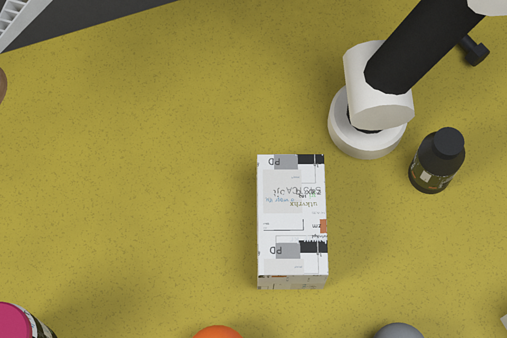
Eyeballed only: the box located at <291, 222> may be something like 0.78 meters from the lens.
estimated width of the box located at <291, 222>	0.067 meters
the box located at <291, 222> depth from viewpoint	0.847 meters
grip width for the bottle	0.044 meters
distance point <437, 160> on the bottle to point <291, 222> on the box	0.157 meters
